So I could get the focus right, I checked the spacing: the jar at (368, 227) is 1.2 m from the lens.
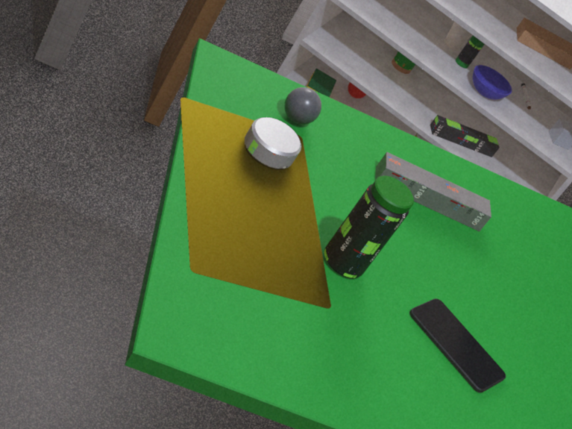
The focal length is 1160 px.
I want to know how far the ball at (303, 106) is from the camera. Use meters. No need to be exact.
1.4 m
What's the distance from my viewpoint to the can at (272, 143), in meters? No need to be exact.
1.3 m
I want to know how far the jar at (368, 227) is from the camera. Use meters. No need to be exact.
1.2 m
